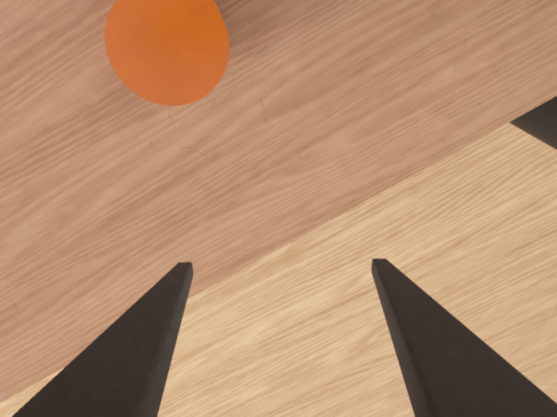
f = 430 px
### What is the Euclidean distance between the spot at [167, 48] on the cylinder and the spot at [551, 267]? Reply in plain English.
The Euclidean distance from the spot at [167, 48] on the cylinder to the spot at [551, 267] measures 144.1 centimetres.

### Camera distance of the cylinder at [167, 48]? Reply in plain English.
Seen from the camera, the cylinder at [167, 48] lies at a depth of 17.1 centimetres.

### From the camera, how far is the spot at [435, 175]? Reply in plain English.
Along the camera's viewing axis, the spot at [435, 175] is 103.6 centimetres out.

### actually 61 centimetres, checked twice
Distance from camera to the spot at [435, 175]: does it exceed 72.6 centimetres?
no

